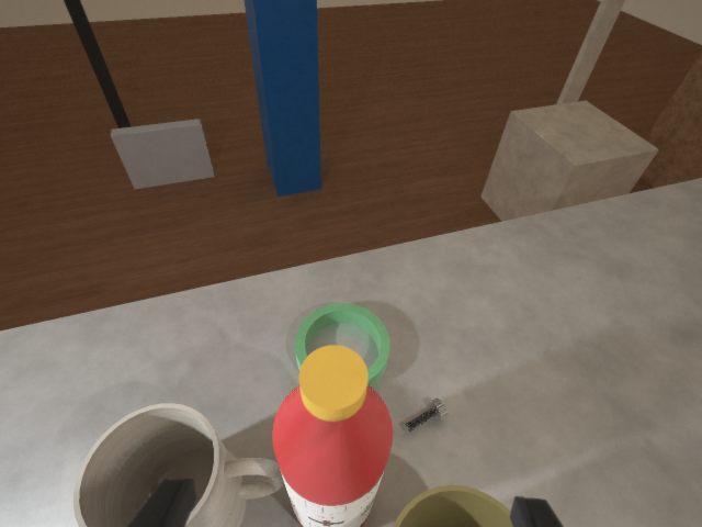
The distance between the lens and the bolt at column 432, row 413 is 37 centimetres.
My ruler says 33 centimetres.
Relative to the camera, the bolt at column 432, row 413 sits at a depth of 33 centimetres.
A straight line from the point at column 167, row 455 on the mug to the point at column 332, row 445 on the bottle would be 18 centimetres long.
